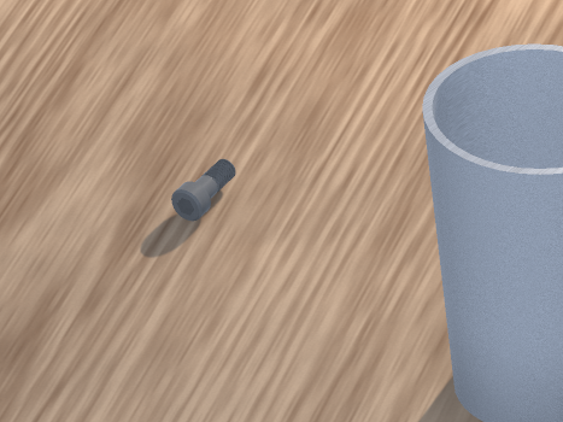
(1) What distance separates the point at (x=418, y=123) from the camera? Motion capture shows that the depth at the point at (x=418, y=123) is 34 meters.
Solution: That 34 meters doesn't fit this picture. I'd estimate 1.53 meters.
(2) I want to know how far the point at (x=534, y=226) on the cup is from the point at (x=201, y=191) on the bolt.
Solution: It comes to 0.18 meters.
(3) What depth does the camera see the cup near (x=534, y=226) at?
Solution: Somewhere near 1.33 meters.
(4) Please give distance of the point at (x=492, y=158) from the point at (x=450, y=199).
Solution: I'd say 0.05 meters.
